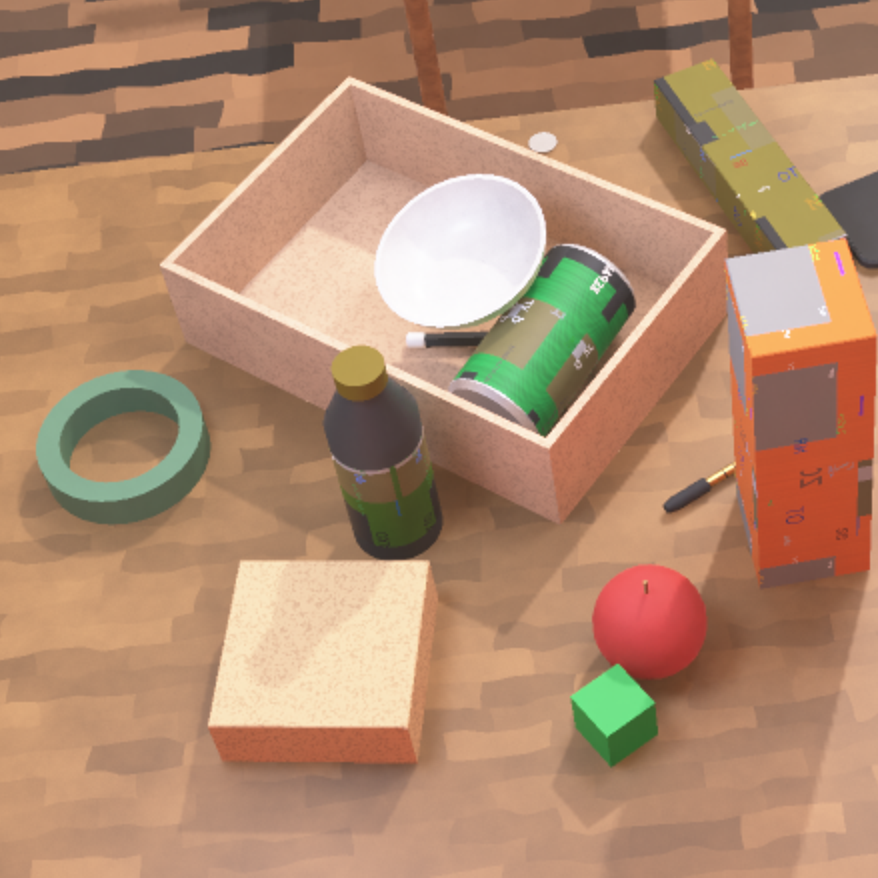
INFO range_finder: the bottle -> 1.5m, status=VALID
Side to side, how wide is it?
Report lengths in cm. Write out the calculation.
Depth = 150.0 cm, as given
Edge pixels: (334, 463), (424, 442)
Apparent span = √((424 − 334)² + (463 − 442)²) = 92 px
Focal length ≈ 2160 px
Physical span = depth × apparent span ÷ focal length = 150.0 × 92 ÷ 2160 = 6.4 cm
